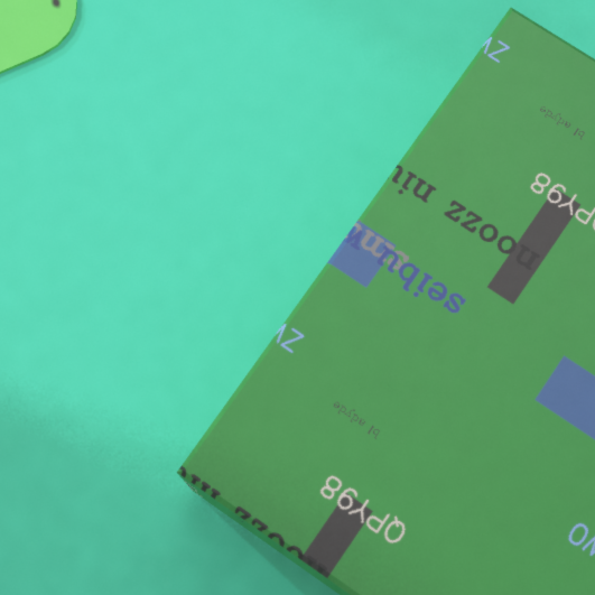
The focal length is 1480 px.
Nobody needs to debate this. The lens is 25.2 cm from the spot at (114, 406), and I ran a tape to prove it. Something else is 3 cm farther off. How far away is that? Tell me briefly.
It works out to 28.2 cm.
